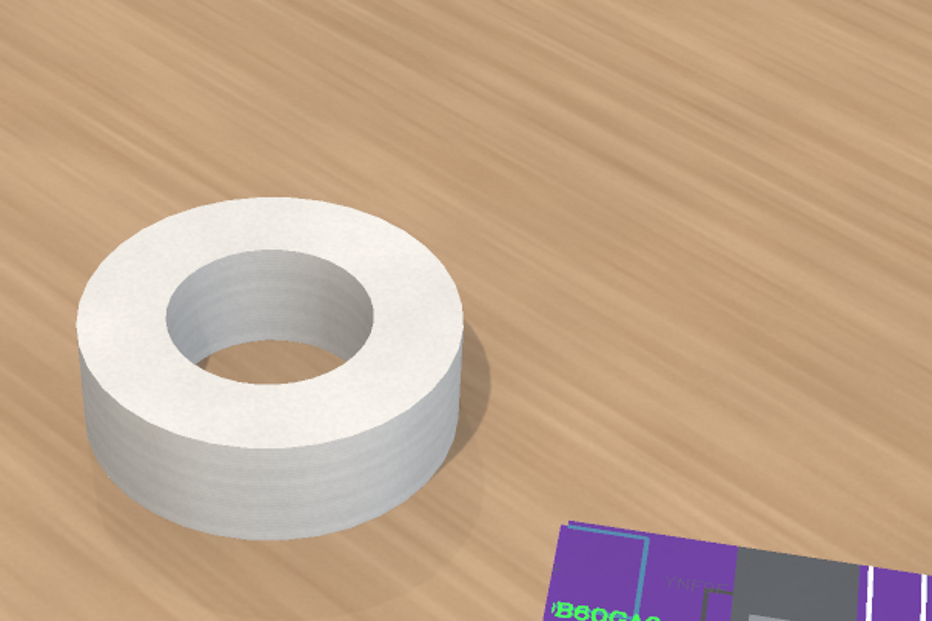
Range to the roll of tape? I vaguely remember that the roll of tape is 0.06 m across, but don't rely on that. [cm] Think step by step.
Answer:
Physical size: about 5.7 cm
Opposite edges: (80, 369), (459, 369)
Size in the image = 459 - 80 = 379 px
Focal length: about 2270 px
Distance = focal length * physical size / size in the image = 2270 * 5.7 / 379 = 34.1 cm
